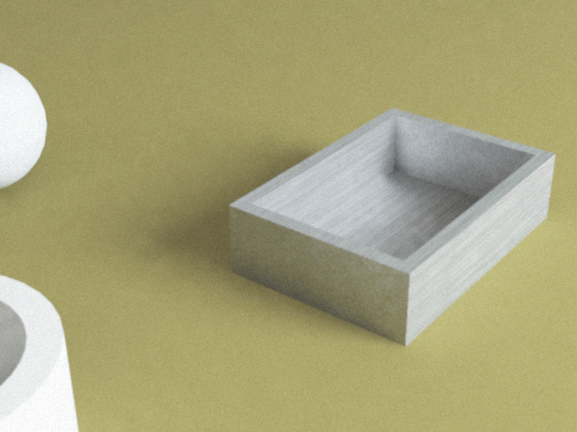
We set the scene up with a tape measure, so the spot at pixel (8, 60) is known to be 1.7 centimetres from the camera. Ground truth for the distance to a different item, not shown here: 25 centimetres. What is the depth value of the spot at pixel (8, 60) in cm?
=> I think there's been a mix-up: it looks like 67 centimetres, not 1.7 centimetres.
